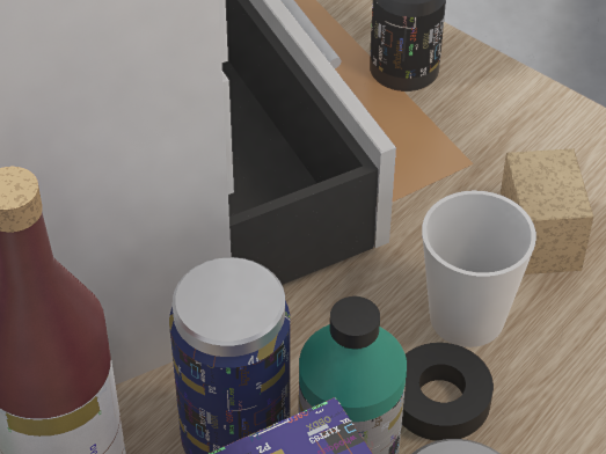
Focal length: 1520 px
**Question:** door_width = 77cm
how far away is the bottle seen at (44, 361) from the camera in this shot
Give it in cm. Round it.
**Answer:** 83

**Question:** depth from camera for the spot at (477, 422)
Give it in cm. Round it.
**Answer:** 103

